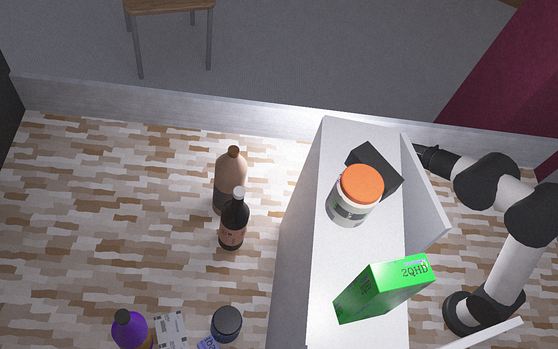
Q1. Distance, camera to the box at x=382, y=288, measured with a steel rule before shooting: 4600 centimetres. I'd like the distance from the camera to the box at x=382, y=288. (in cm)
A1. That 4600 centimetres doesn't fit this picture. I'd estimate 55.5 centimetres.

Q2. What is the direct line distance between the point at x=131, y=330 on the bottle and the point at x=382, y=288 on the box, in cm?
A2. 62 centimetres

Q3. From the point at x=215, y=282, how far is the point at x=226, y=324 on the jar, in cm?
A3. 17.5 centimetres

